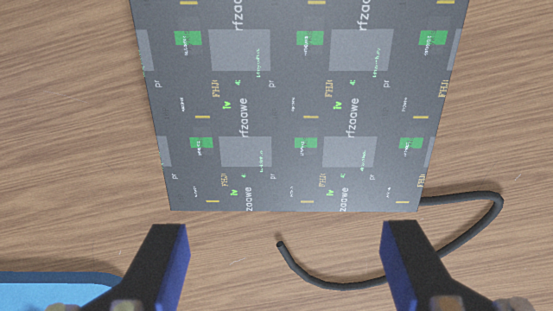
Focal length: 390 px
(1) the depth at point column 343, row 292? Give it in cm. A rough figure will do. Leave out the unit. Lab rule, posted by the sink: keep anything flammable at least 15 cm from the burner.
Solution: 35
